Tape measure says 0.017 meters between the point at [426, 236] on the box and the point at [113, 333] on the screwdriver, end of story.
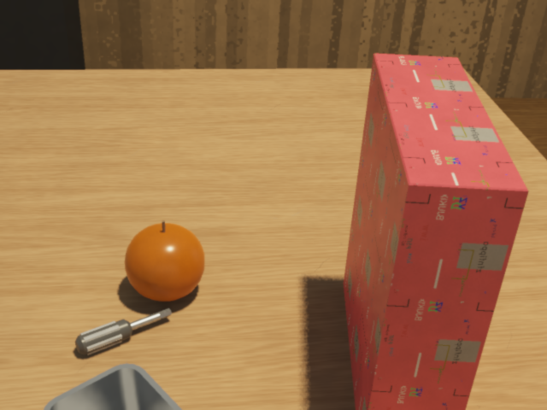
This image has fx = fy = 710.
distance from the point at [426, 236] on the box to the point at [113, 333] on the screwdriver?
Roughly 0.271 meters. The 0.017 meters figure must have the wrong number or unit.

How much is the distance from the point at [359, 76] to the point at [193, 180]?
0.369 meters.

